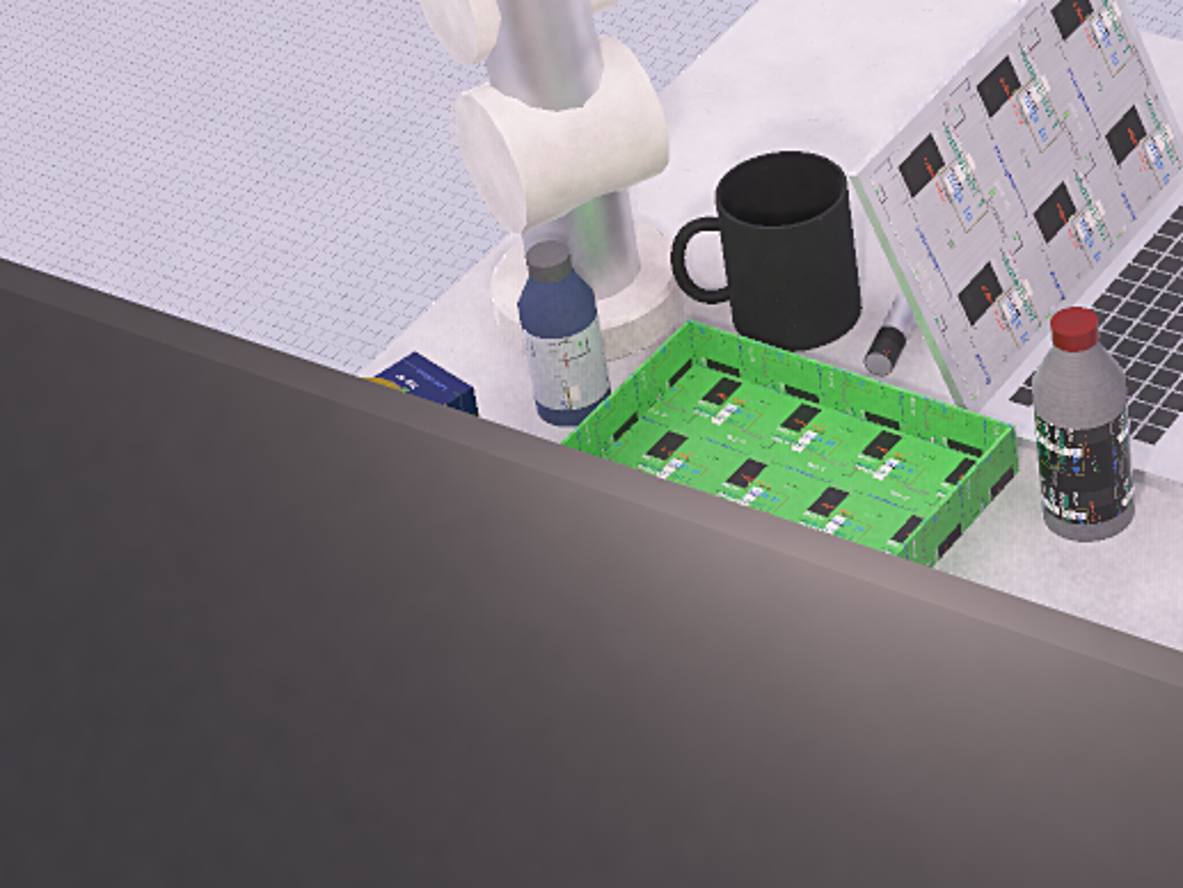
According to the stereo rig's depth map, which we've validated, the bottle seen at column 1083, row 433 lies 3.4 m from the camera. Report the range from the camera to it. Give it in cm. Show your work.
Distance from the camera = 340.0 cm (from the question)
There's nothing to calculate: the depth is 340.0 cm.
